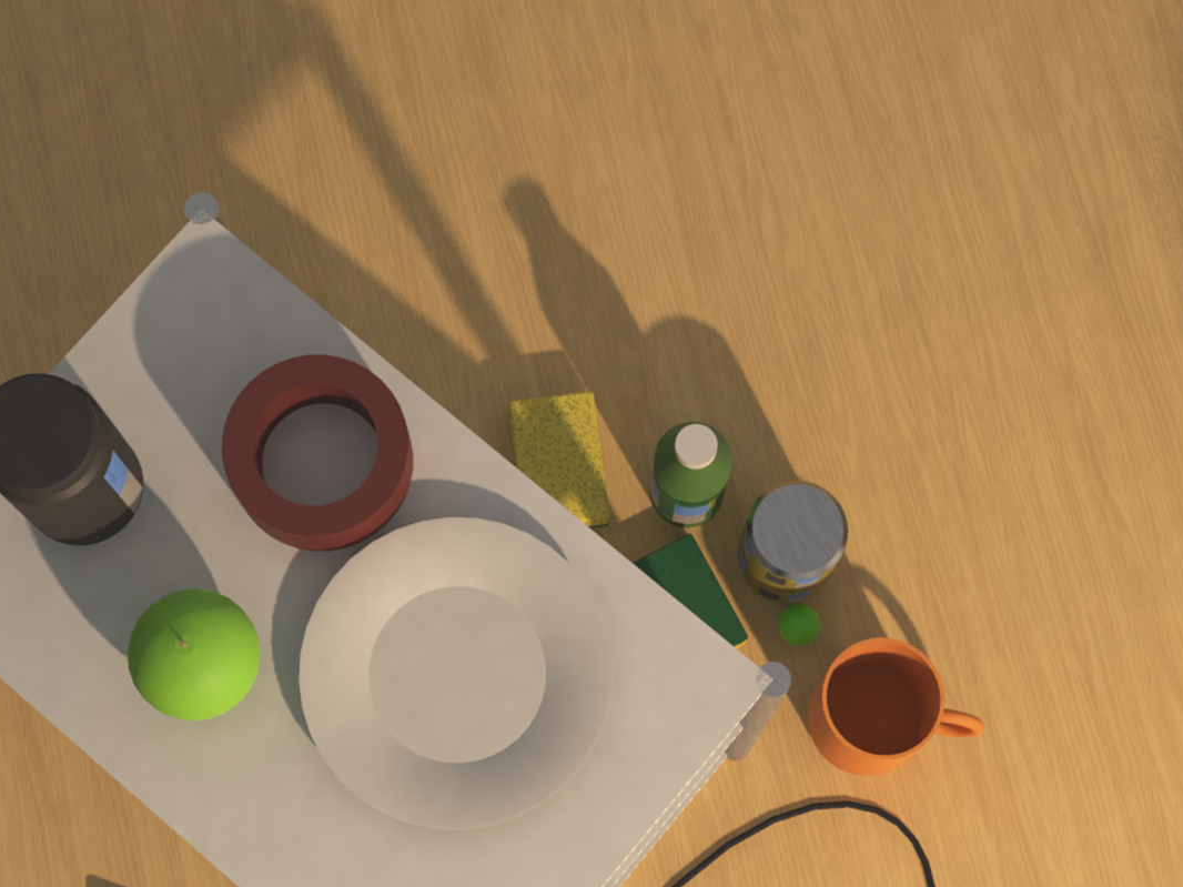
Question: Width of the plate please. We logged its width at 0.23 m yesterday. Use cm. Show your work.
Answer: True size ≈ 23.0 cm (as stated)
There's nothing to calculate: the width is 23.0 cm.
